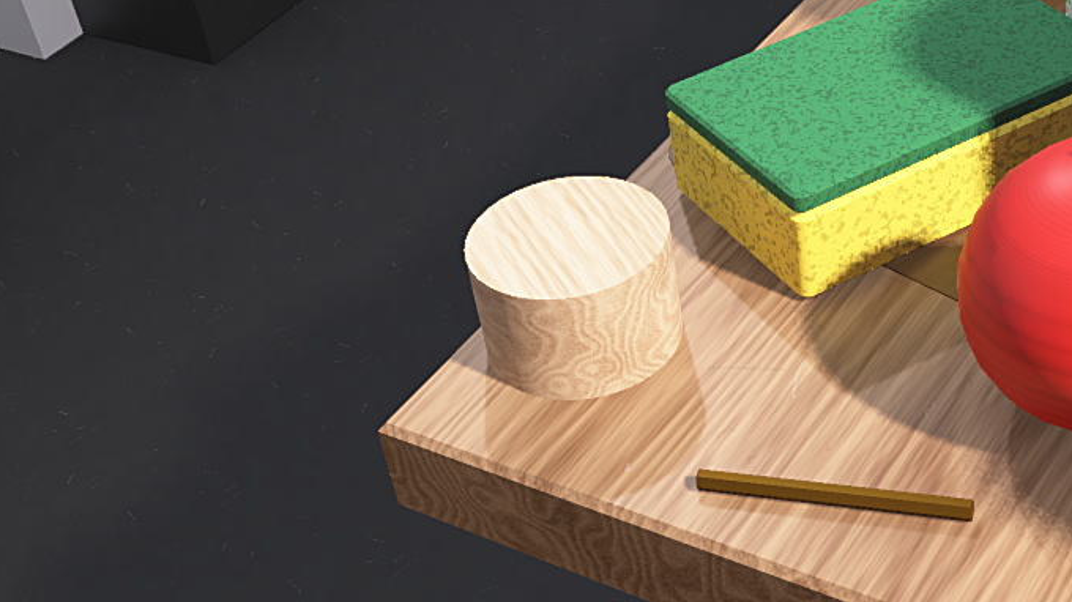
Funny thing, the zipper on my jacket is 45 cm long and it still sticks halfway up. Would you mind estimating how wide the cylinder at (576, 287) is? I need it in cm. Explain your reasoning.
Distance: about 42.3 cm
Edges: (479, 307), (675, 268)
Size in the image = sqrt((675 - 479)^2 + (307 - 268)^2) = 200 px
Focal length: about 1760 px
Actual size = distance * size in the image / focal length = 42.3 * 200 / 1760 = 4.8 cm
